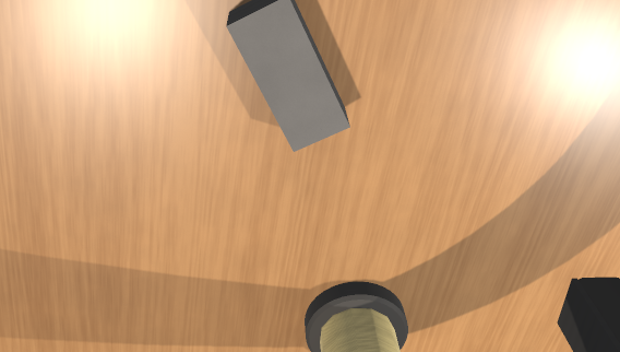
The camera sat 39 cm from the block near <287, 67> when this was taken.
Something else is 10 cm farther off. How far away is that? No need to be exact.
49 cm
